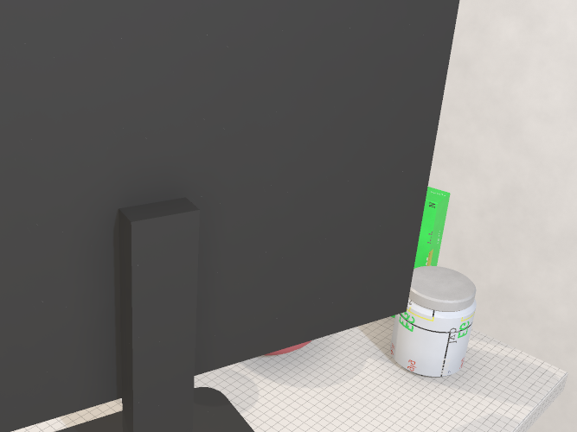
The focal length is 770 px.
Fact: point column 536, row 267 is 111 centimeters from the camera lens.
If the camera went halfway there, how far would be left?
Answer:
55.5 centimeters
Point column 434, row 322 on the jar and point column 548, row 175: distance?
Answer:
39.4 centimeters
